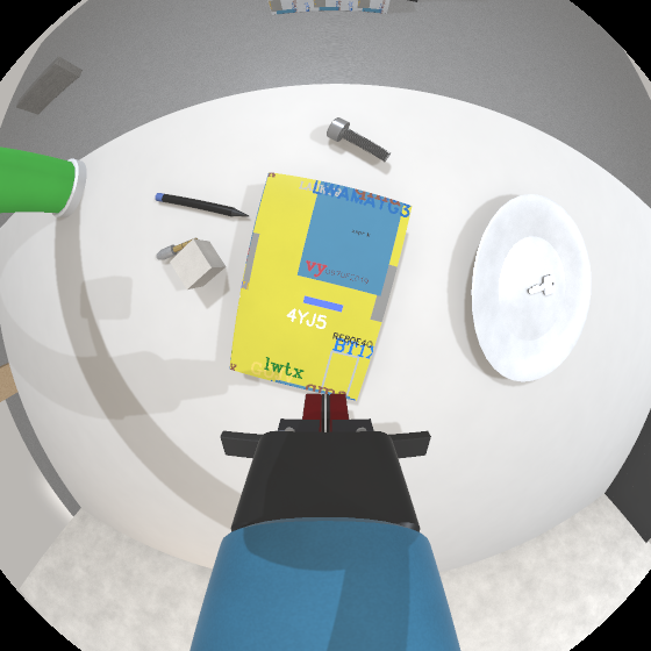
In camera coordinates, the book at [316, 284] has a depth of 20 centimeters.
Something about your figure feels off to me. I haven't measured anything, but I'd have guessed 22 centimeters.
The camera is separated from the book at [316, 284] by 20 centimeters.
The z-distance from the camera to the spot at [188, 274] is 19.8 centimeters.
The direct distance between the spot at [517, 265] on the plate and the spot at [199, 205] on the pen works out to 33.4 centimeters.
